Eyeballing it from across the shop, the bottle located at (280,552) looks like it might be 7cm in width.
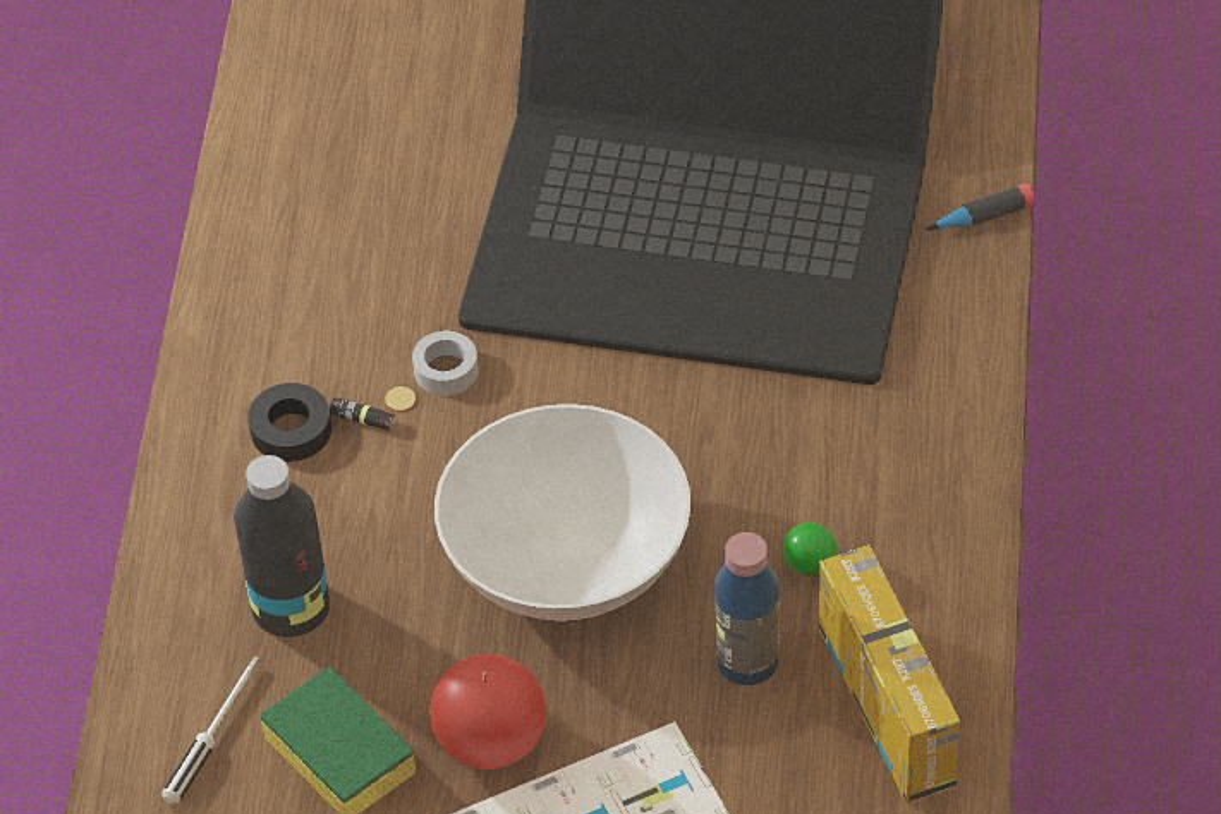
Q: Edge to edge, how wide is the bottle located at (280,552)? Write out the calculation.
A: Depth ≈ 282.9 cm
Endpoints: (241, 553), (317, 539)
Size in the image = √((317 − 241)² + (553 − 539)²) = 77 px
Focal length ≈ 3890 px
True size = depth × size in the image ÷ focal length = 282.9 × 77 ÷ 3890 = 5.6 cm
